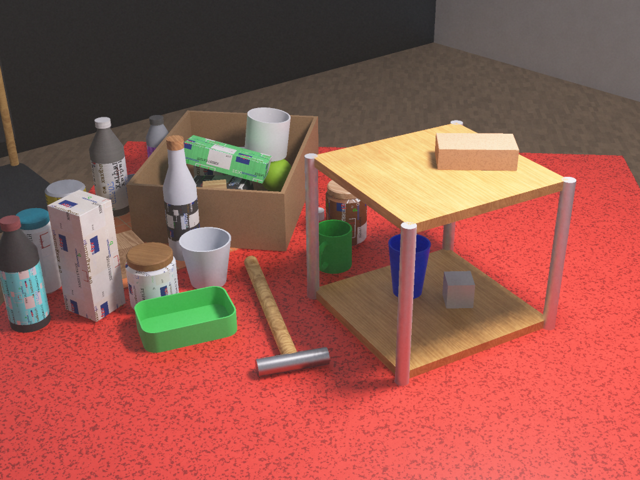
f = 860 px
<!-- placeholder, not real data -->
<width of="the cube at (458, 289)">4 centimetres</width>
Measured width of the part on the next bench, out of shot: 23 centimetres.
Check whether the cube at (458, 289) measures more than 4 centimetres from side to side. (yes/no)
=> Yes.
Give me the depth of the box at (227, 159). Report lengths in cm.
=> 169 centimetres.
